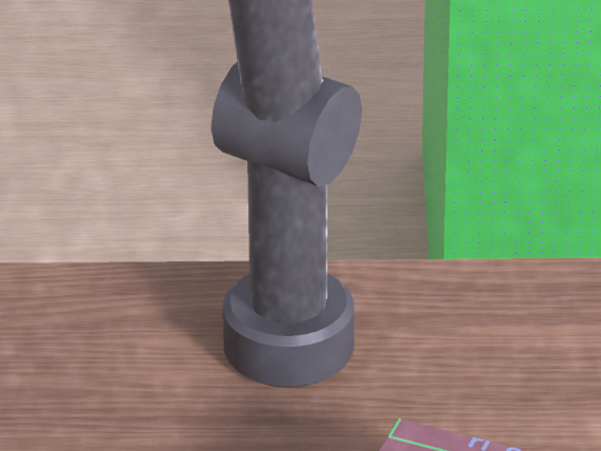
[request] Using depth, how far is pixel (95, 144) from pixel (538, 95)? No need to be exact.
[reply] 0.7 meters
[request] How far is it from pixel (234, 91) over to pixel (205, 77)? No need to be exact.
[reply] 1.7 meters
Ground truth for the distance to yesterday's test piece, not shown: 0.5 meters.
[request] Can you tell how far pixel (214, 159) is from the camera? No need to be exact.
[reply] 3.4 meters
